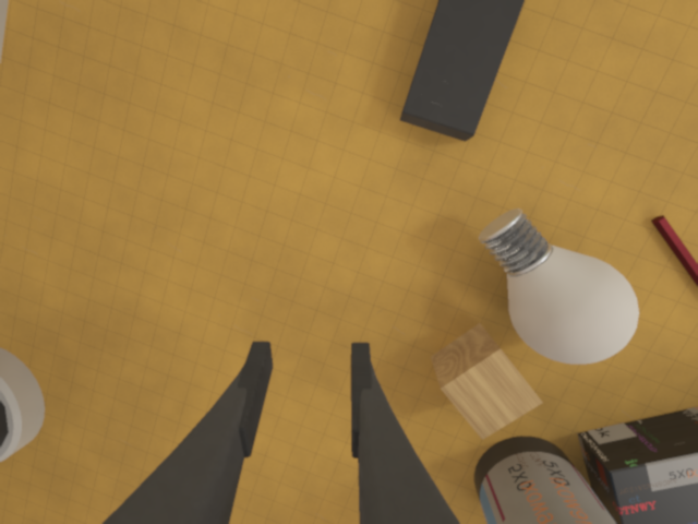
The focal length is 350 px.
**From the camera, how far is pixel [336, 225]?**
~21.8 cm

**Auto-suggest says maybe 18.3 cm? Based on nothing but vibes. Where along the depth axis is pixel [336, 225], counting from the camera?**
~21.8 cm

